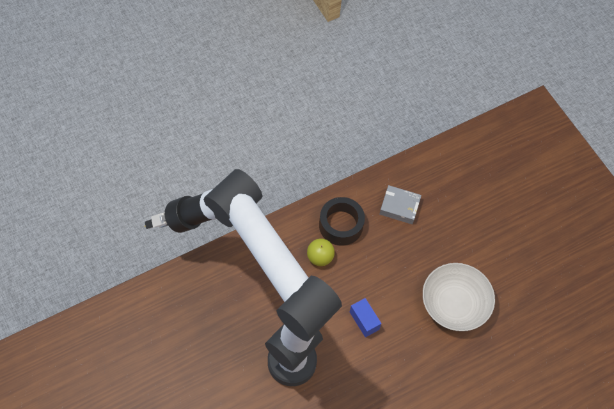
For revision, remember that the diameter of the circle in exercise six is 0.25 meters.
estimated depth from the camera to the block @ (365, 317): 2.2 meters
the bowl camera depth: 2.3 meters
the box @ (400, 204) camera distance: 2.3 meters
